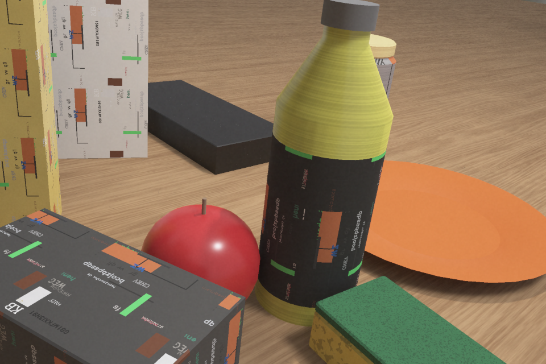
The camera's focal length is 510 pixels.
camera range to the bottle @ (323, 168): 0.281 metres
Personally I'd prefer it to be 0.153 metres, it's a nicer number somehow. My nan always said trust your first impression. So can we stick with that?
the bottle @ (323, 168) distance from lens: 0.281 metres
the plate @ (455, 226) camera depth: 0.465 metres
